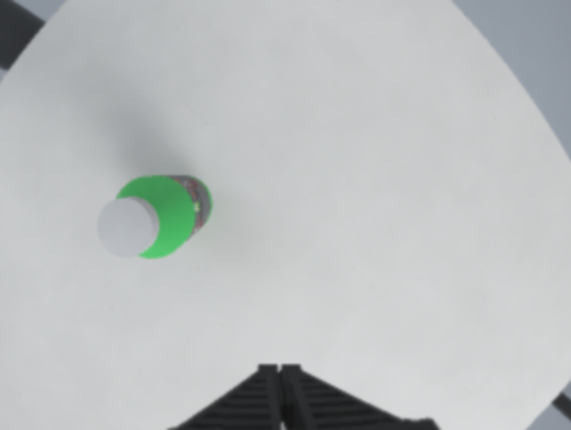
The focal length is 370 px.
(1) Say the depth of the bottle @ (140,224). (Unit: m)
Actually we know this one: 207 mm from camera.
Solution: 0.207 m
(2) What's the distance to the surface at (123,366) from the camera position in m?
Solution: 0.399 m
